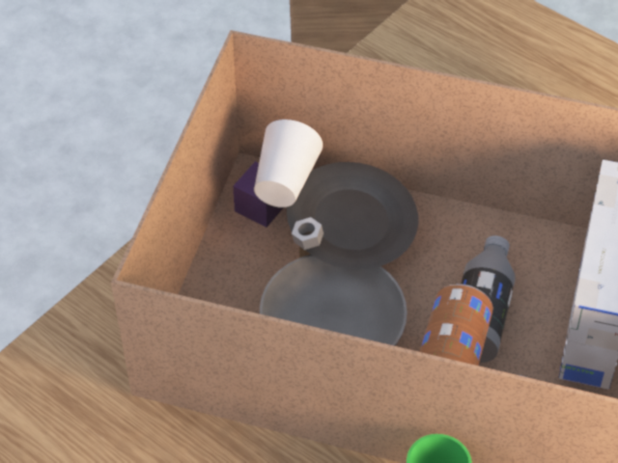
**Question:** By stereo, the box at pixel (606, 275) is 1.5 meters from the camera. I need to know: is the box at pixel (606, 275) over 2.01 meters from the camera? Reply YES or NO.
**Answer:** NO

